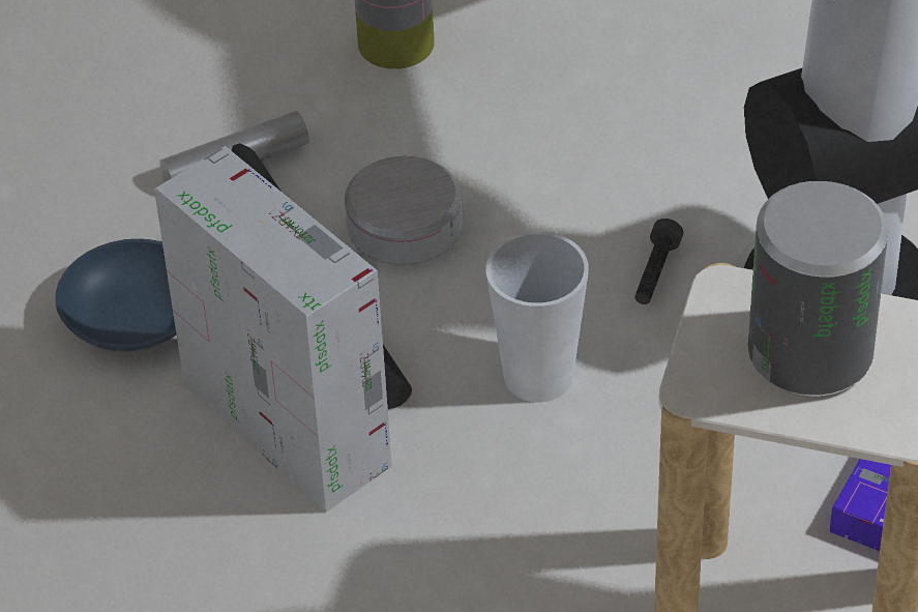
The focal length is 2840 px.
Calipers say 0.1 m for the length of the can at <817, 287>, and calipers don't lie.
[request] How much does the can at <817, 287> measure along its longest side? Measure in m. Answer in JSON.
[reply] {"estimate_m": 0.1}
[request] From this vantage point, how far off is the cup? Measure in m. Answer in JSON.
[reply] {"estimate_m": 1.52}
